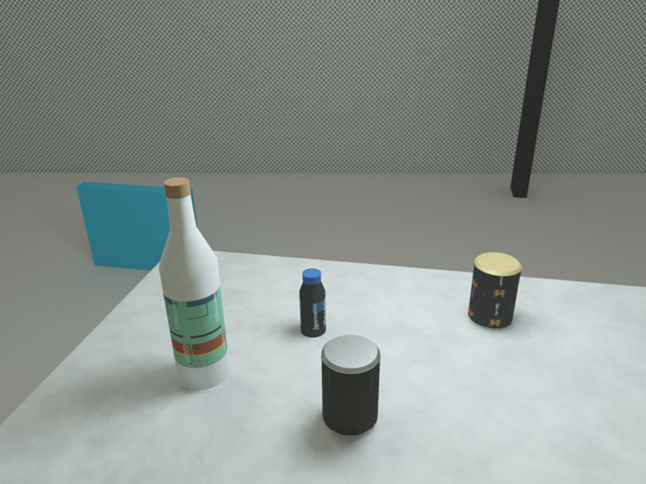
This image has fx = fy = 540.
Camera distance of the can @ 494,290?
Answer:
~85.1 cm.
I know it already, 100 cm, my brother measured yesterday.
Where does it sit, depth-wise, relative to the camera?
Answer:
100 cm.
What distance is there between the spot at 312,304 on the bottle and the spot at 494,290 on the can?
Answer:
~33.9 cm.
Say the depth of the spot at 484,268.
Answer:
~99.9 cm.
